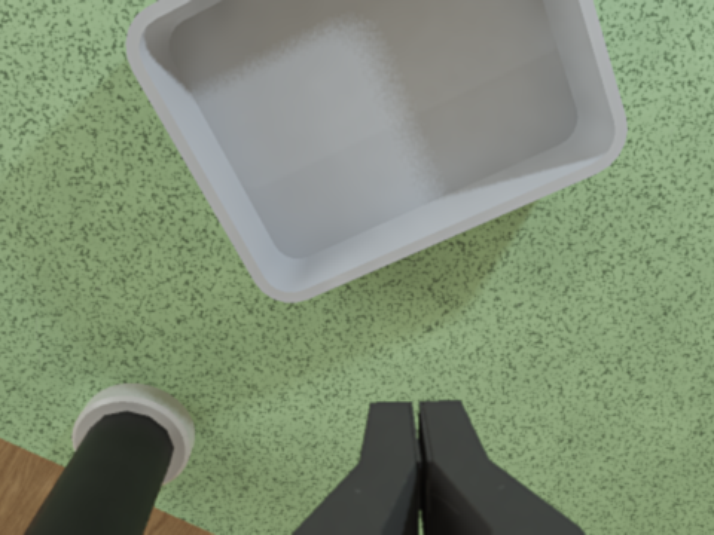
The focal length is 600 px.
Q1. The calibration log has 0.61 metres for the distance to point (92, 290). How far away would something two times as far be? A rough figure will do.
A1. 1.22 metres

